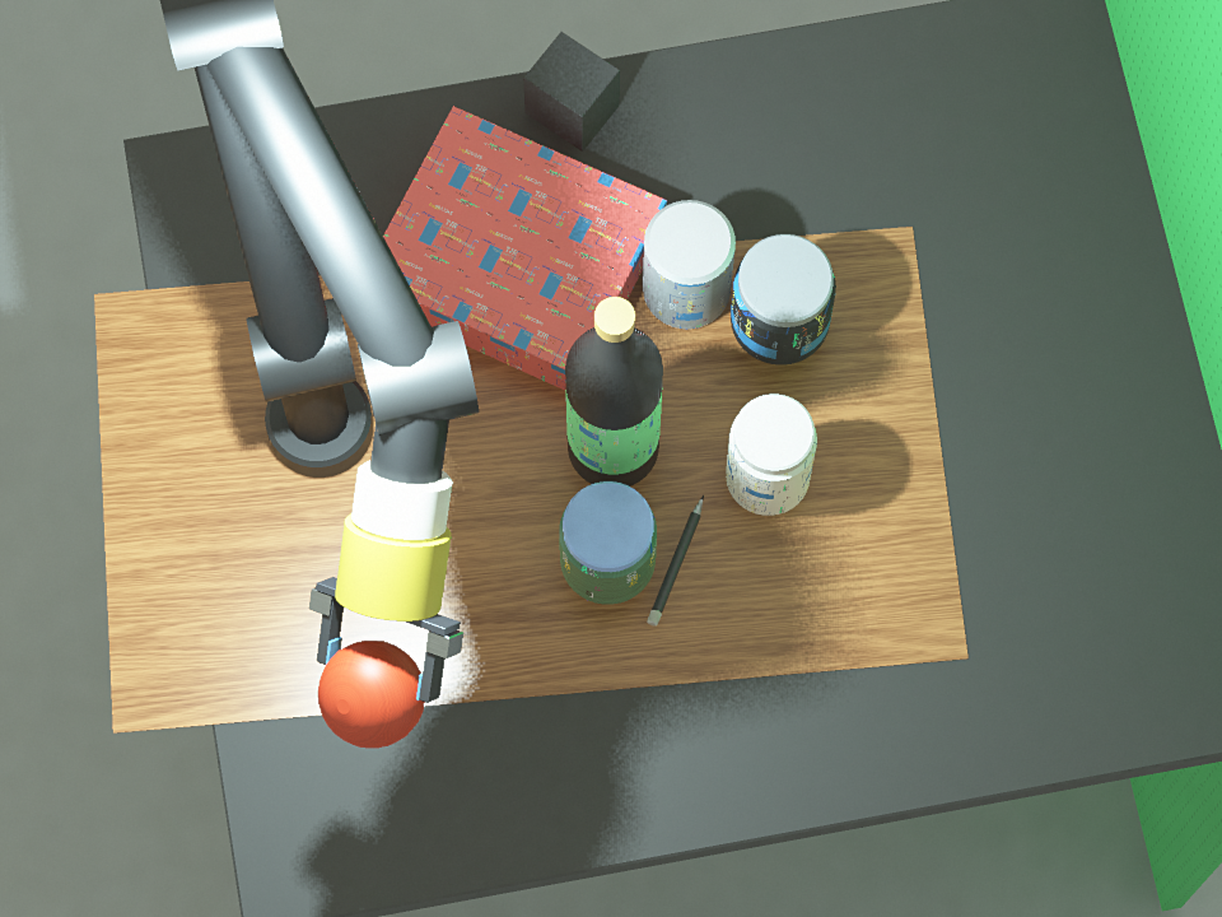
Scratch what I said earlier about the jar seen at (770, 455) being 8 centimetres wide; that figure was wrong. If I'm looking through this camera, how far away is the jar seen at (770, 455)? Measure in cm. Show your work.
Real span ≈ 6.8 cm
Edge pixels: (730, 447), (813, 462)
Span in the image = √((813 - 730)² + (462 - 447)²) = 84 px
Focal length ≈ 3270 px
Distance from the camera = focal length × real span / span in the image = 3270 × 6.8 / 84 = 264.7 cm
